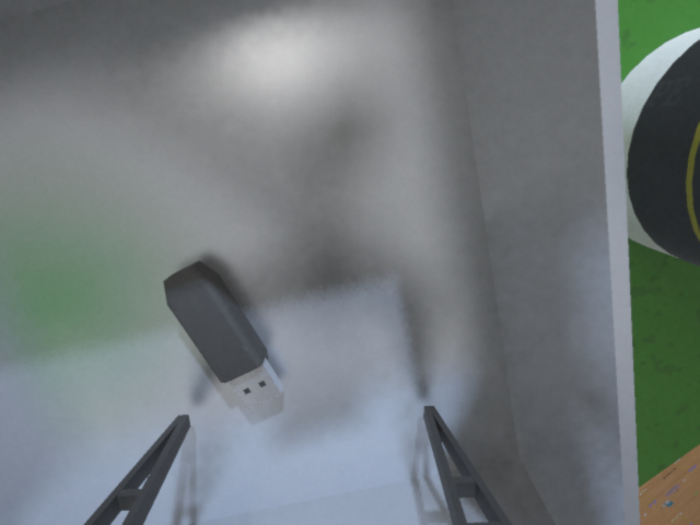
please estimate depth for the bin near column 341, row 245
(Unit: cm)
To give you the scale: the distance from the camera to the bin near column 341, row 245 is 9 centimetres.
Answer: 9 centimetres
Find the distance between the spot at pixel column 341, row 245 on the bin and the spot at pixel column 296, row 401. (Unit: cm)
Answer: 4 centimetres
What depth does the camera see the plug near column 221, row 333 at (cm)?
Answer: 9 centimetres
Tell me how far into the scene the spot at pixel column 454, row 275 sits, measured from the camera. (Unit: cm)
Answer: 9 centimetres
